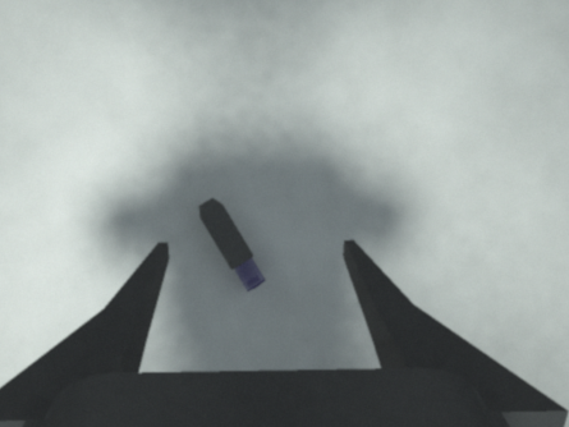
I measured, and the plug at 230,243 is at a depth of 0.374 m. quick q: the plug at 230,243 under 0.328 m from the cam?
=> No
